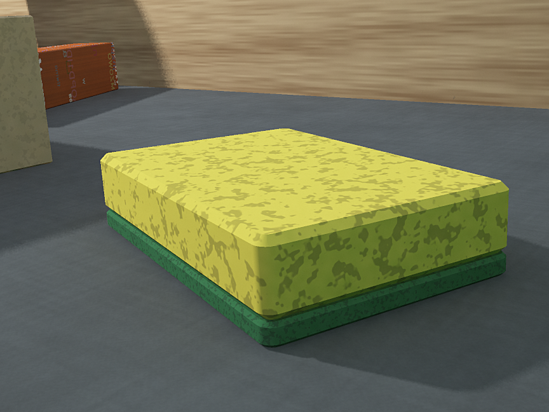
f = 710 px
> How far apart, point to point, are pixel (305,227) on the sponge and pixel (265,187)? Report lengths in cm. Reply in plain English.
Taking depth into account, pixel (305,227) on the sponge and pixel (265,187) are 3.6cm apart.
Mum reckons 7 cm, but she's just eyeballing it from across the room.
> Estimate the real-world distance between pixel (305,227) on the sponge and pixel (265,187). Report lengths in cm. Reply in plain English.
Measured point to point, pixel (305,227) on the sponge and pixel (265,187) are 3.6cm apart.
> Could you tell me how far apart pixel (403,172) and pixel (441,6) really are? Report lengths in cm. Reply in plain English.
As the crow flies, pixel (403,172) to pixel (441,6) is 34.8cm.
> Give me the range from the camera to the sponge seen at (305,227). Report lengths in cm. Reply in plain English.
The sponge seen at (305,227) is at a depth of 14.9cm.
